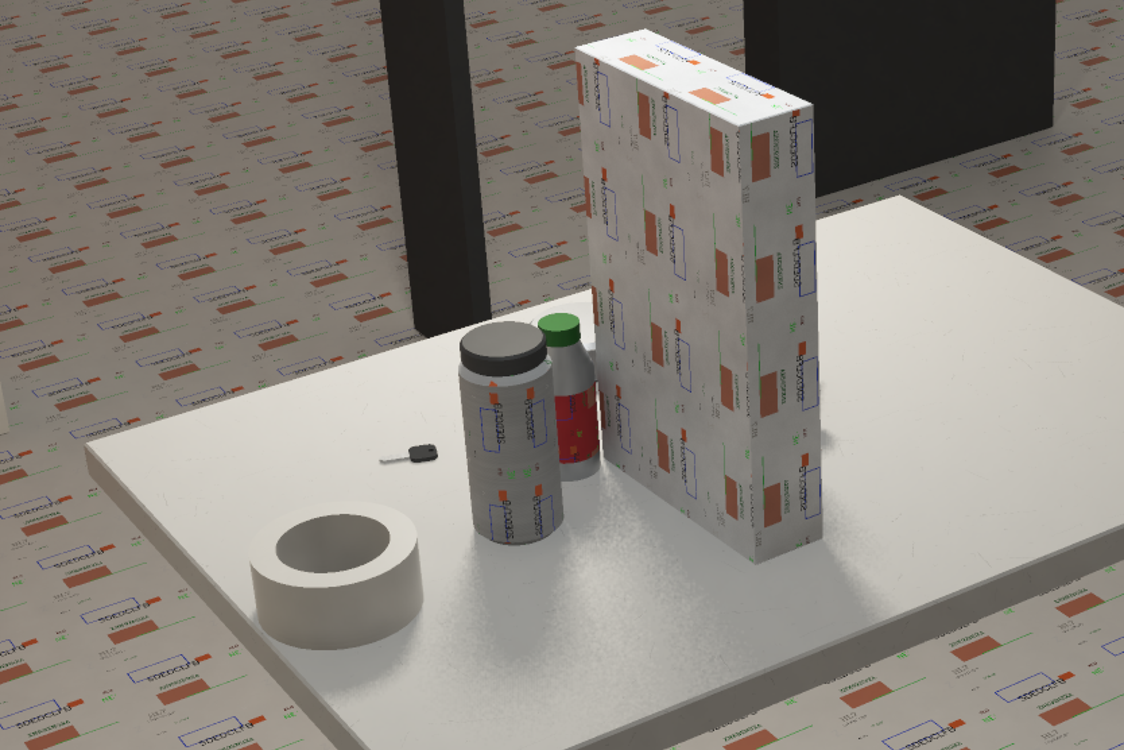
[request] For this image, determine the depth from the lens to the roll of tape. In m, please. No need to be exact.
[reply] 1.6 metres.
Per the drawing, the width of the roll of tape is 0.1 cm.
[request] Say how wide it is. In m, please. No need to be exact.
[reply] 0.1 cm can't be right. It looks like about 0.1 metres.
